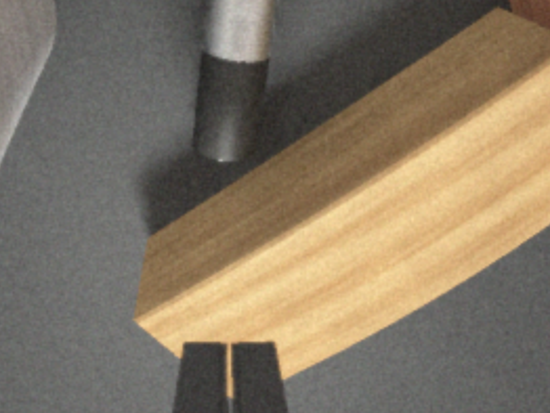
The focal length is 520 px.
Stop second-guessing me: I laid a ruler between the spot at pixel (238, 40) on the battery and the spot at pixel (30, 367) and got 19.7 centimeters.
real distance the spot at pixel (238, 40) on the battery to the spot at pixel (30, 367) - 19.7 centimeters
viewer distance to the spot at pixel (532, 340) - 26.4 centimeters
